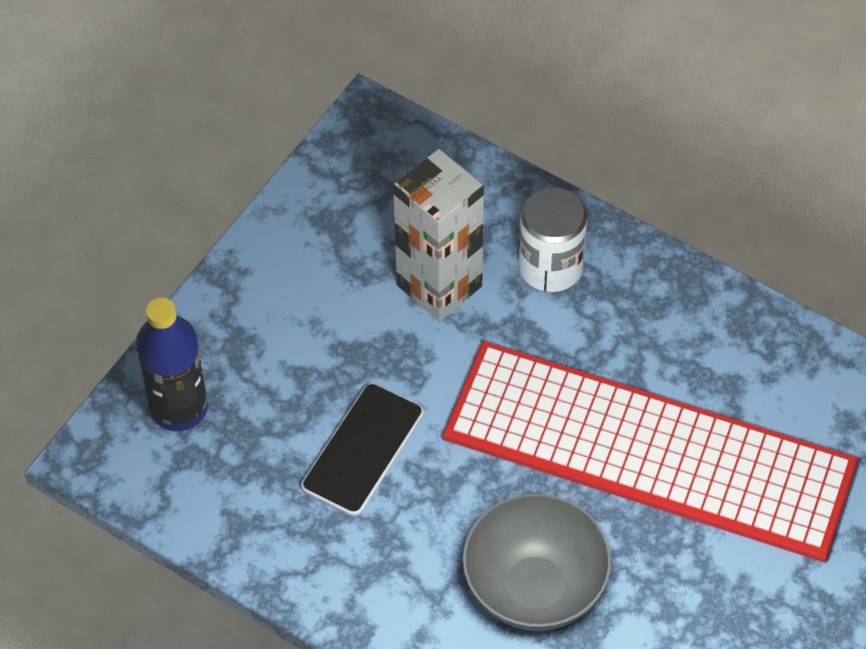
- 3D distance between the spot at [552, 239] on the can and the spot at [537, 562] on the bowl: 0.36 m.
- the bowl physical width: 0.15 m.
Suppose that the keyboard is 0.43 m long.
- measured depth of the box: 2.67 m.
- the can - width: 0.07 m.
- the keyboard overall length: 0.43 m.
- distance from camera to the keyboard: 2.71 m.
